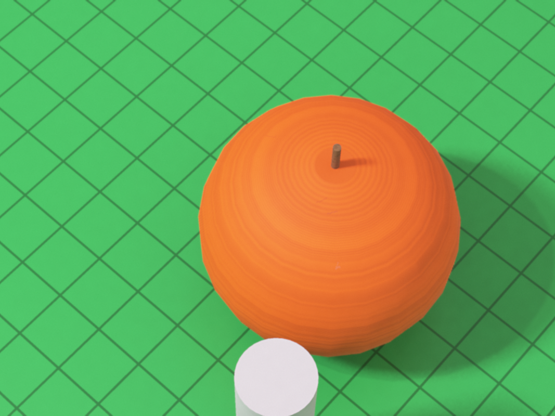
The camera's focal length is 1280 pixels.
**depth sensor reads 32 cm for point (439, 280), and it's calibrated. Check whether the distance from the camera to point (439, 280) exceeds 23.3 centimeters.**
Yes.

